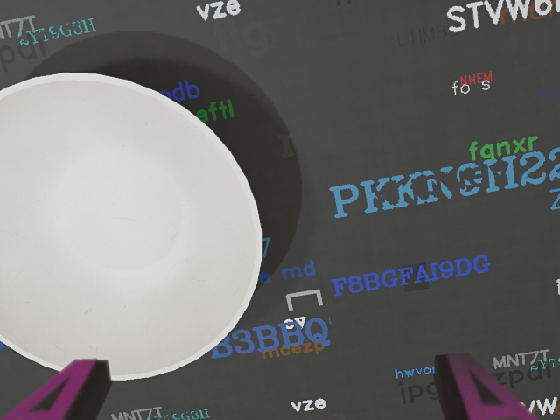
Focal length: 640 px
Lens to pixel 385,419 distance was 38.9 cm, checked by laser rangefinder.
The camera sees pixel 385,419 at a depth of 38.9 cm.
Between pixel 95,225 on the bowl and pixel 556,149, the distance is 24.5 cm.
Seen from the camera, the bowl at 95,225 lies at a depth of 34.9 cm.
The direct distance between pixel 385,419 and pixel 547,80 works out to 21.8 cm.
